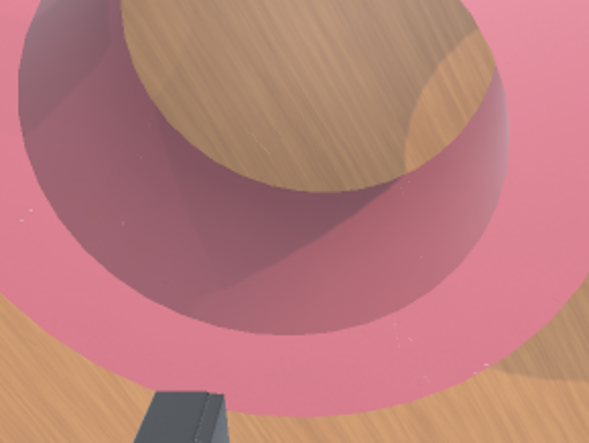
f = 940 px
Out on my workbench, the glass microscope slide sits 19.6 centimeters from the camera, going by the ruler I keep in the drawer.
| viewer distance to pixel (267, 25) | 18.7 centimeters |
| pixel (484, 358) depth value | 16.3 centimeters |
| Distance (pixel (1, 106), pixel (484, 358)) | 8.9 centimeters |
